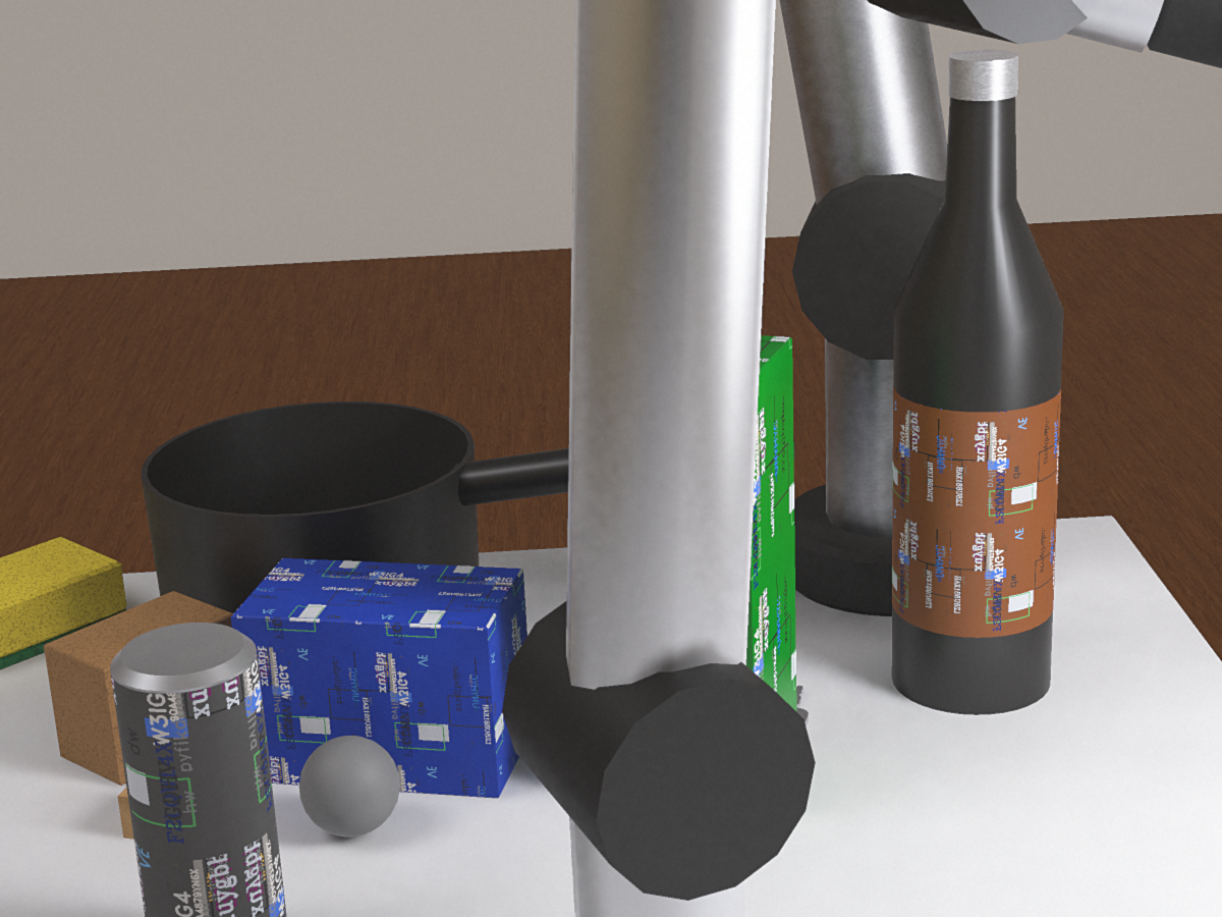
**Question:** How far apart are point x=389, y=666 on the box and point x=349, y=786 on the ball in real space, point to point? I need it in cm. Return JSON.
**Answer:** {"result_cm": 6}

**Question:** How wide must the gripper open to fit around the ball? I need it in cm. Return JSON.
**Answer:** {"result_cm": 4.2}

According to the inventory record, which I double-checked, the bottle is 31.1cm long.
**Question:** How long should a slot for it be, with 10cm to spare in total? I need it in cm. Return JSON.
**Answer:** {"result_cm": 41.1}

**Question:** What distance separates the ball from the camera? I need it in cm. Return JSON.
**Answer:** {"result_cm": 87.9}

